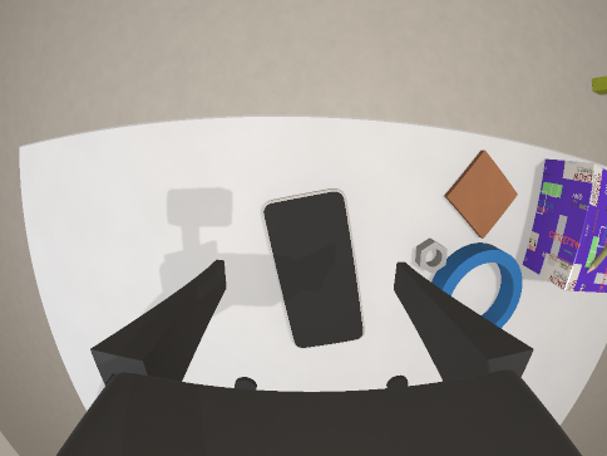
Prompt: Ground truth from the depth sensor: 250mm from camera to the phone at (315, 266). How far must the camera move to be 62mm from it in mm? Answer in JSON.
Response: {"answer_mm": 188}

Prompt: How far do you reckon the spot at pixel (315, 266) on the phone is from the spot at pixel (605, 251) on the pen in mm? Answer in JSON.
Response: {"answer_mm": 283}

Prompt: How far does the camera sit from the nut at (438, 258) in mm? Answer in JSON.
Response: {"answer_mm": 247}

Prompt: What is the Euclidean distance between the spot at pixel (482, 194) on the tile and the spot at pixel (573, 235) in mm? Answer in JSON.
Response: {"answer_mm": 99}

